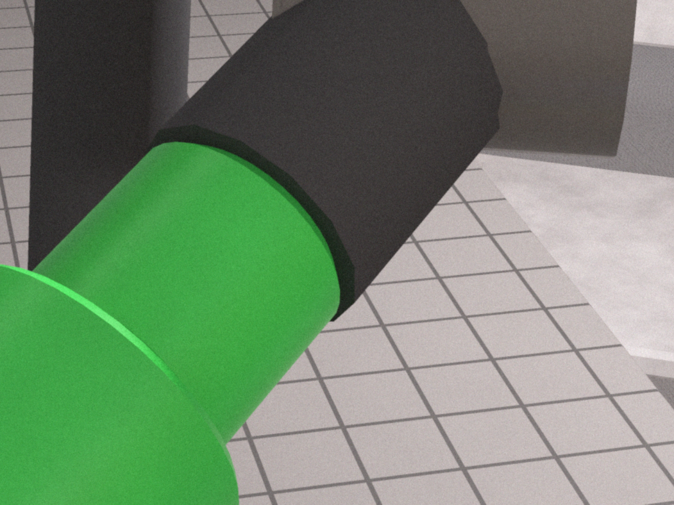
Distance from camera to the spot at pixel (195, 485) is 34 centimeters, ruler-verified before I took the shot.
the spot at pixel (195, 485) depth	34 centimeters.
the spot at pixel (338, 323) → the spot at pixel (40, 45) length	54 centimeters.
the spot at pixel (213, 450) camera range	34 centimeters.
